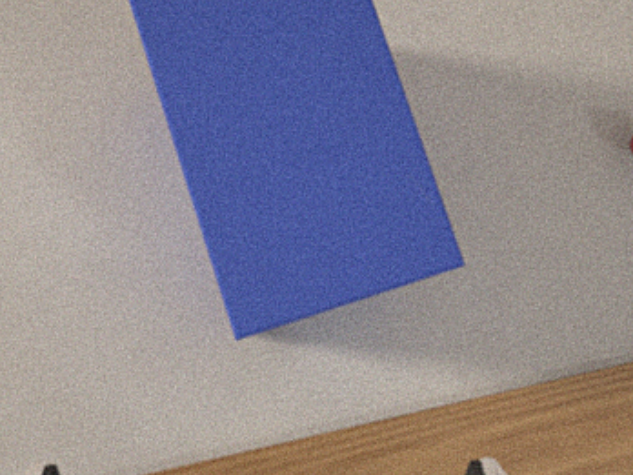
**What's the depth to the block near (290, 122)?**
~107mm.

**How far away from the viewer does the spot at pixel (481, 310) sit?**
~159mm.

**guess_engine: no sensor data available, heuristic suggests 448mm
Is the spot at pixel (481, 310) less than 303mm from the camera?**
Yes.

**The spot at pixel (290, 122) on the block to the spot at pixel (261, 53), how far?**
~14mm.

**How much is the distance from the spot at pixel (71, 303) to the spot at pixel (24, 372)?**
~21mm.

